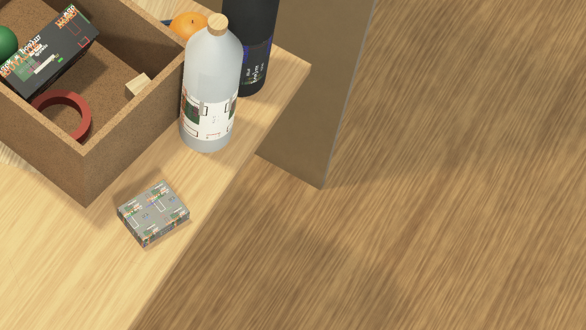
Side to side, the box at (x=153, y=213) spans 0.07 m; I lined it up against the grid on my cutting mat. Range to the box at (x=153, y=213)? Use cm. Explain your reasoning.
Actual size ≈ 7.0 cm (given)
Edge pixels: (128, 229), (178, 197)
Size in the image = √((178 - 128)² + (229 - 197)²) = 59 px
Focal length ≈ 1330 px
Distance = focal length × actual size / size in the image = 1330 × 7.0 / 59 = 157.8 cm
